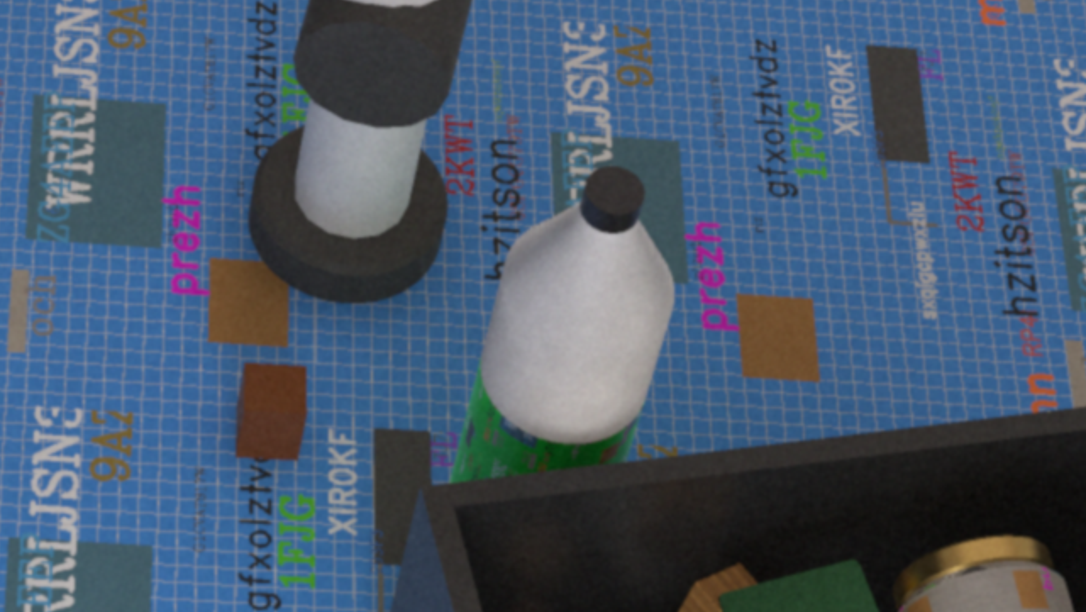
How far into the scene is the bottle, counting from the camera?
2.13 m

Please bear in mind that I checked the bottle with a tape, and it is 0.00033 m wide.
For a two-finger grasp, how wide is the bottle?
That 0.00033 m doesn't fit this picture. I'd estimate 0.09 m.

